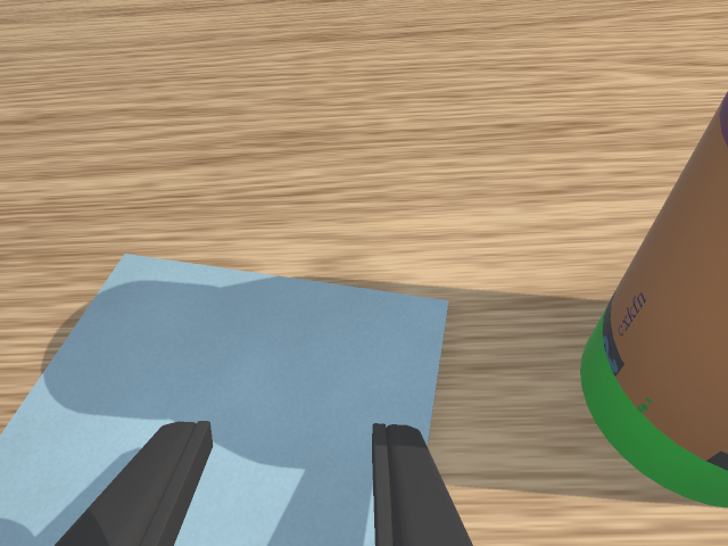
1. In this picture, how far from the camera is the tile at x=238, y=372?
The tile at x=238, y=372 is at a depth of 10.4 centimeters.
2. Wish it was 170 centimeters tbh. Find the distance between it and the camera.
The distance from the camera to the tile at x=238, y=372 is 10.4 centimeters.
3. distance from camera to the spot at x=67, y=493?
Seen from the camera, the spot at x=67, y=493 lies at a depth of 9.1 centimeters.
